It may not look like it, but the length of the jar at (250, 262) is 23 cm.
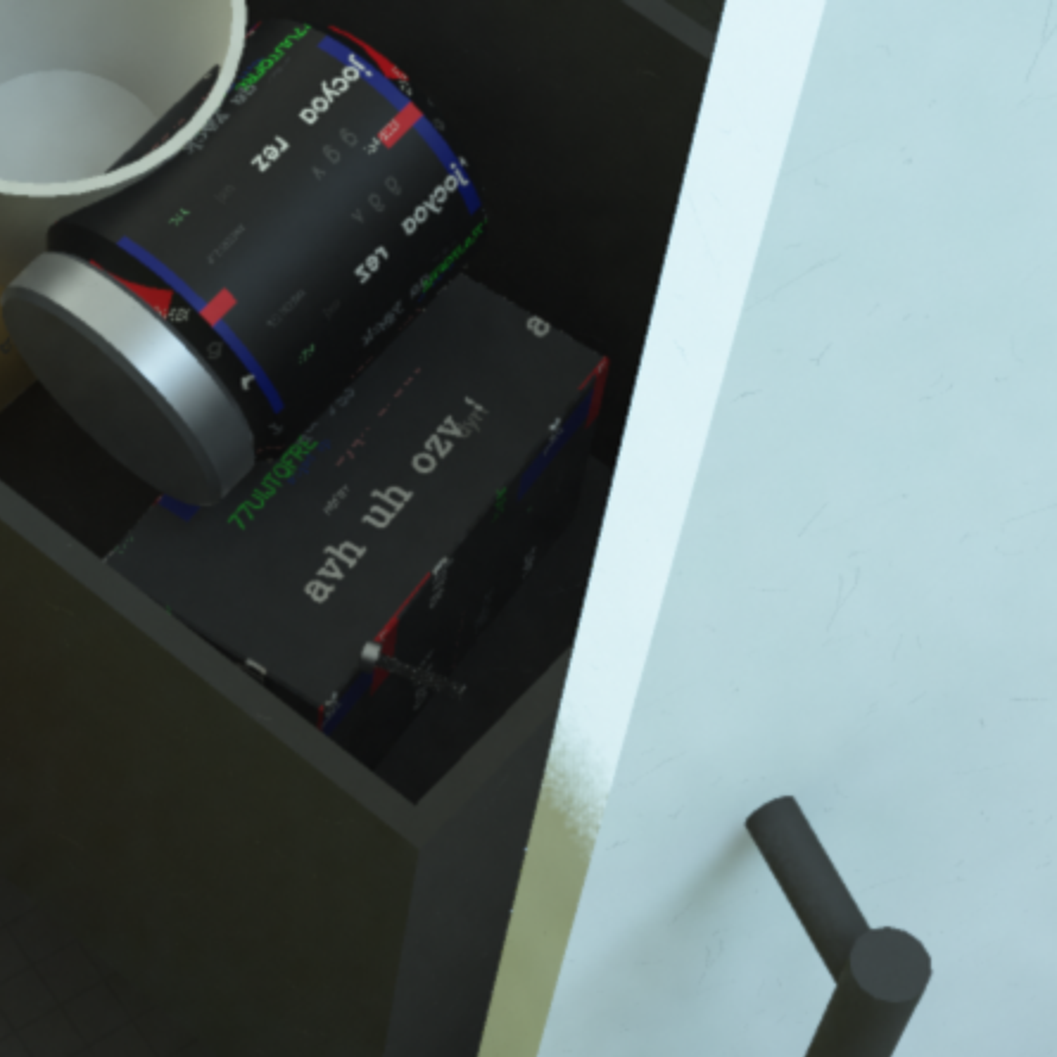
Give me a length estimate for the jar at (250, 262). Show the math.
True size ≈ 23.0 cm (as stated)
Answer: 23.0 cm
